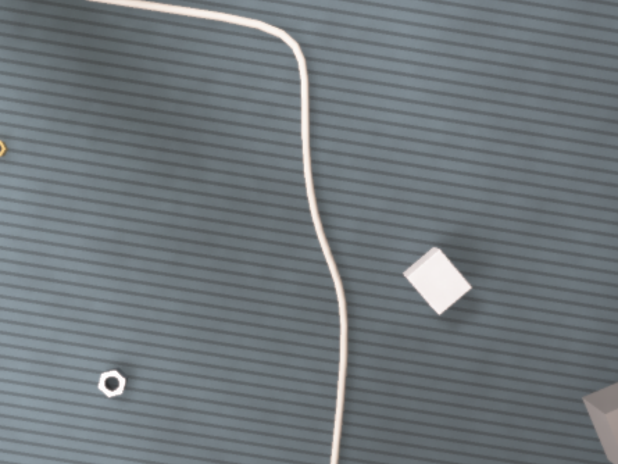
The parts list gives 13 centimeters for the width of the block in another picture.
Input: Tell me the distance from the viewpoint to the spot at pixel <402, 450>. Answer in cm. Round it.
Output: 45 centimeters
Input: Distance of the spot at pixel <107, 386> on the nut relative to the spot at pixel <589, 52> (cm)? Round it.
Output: 39 centimeters
